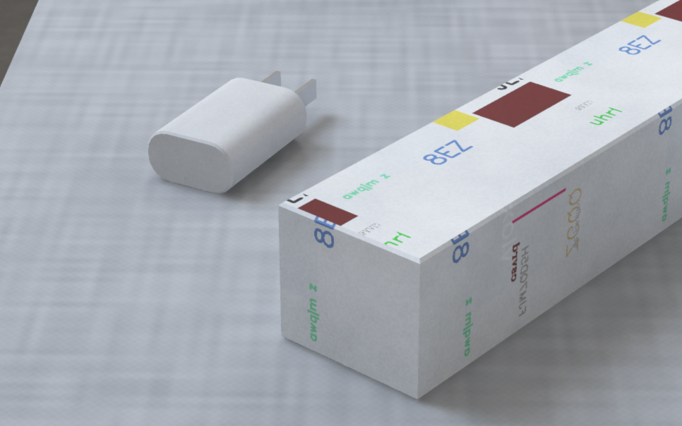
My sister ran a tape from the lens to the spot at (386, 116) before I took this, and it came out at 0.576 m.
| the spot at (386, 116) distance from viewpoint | 0.576 m. |
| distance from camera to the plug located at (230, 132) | 0.53 m. |
